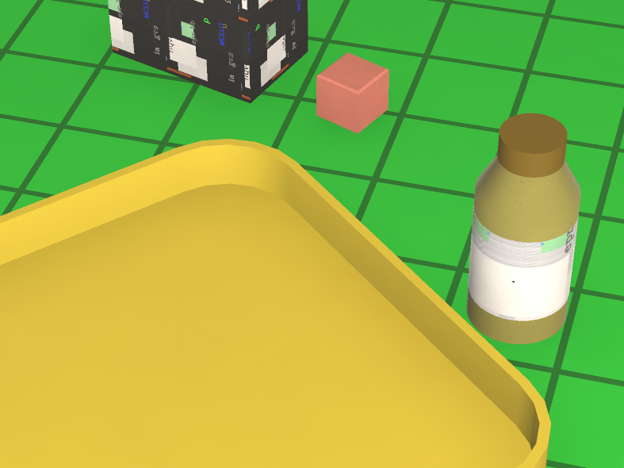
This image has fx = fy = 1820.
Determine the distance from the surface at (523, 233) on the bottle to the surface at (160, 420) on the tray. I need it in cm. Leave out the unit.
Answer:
18
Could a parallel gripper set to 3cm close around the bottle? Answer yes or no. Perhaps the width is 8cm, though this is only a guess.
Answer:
No
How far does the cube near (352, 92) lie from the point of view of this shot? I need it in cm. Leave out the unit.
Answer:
96
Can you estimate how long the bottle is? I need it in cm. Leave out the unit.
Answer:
11
